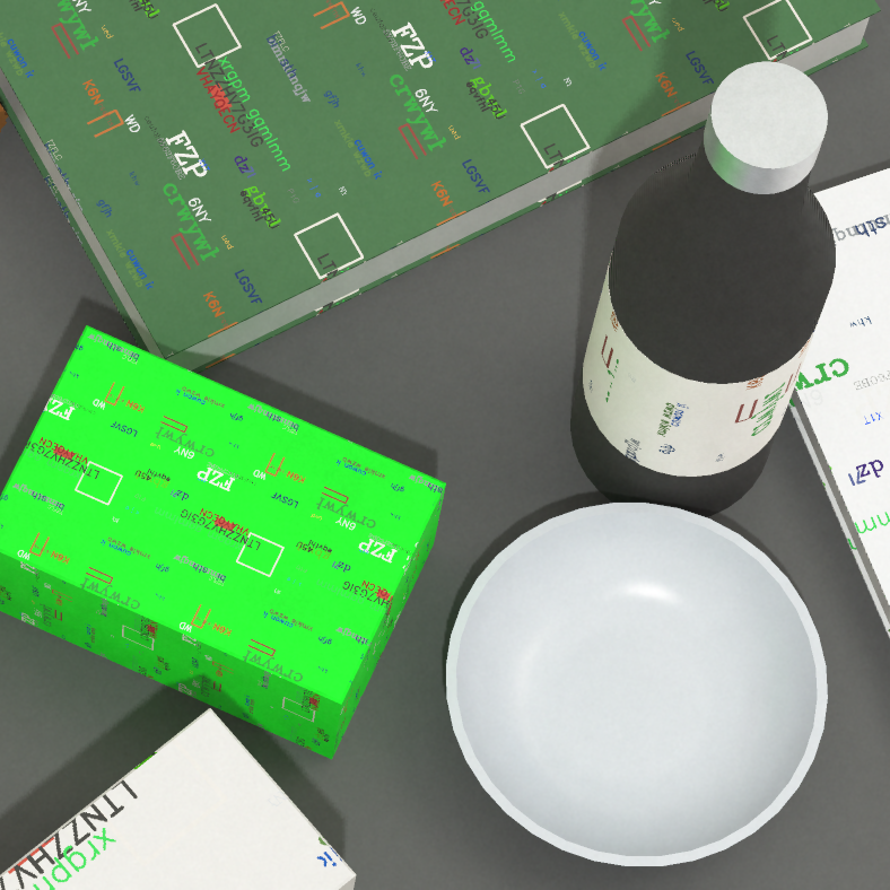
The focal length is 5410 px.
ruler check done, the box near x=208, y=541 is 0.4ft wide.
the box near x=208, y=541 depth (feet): 5.3
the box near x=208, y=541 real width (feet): 0.4
